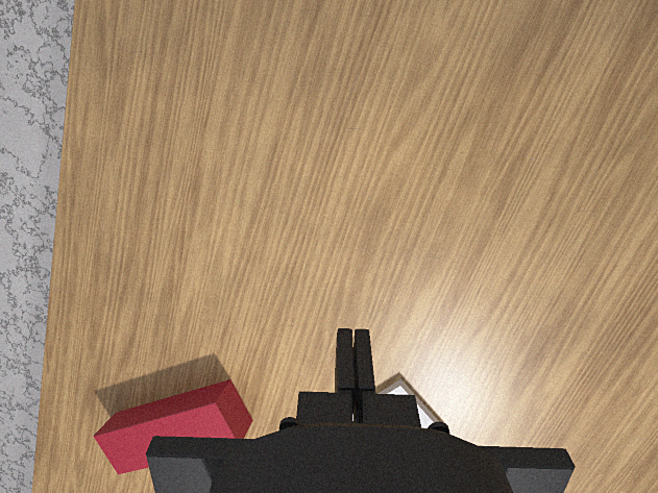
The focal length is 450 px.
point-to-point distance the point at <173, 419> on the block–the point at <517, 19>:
37.1 cm
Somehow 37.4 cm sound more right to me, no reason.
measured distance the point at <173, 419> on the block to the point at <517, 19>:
37.1 cm
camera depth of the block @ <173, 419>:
36.1 cm
